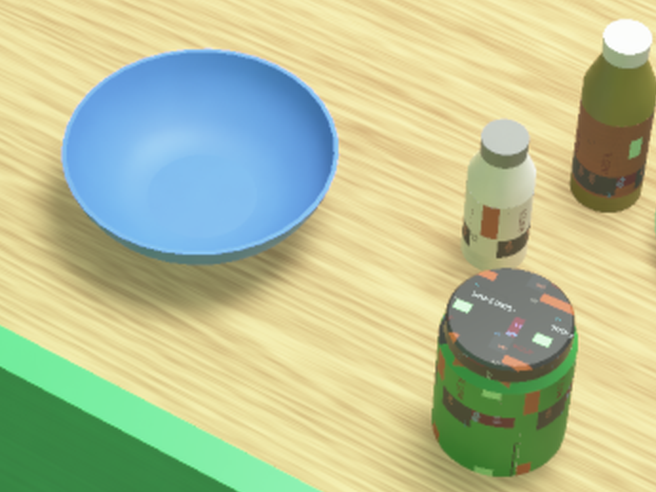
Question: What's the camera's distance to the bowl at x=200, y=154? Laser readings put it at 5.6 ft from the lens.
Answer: That's 5.6 ft.

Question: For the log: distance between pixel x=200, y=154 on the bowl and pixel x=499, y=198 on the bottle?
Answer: I get 0.7 ft.

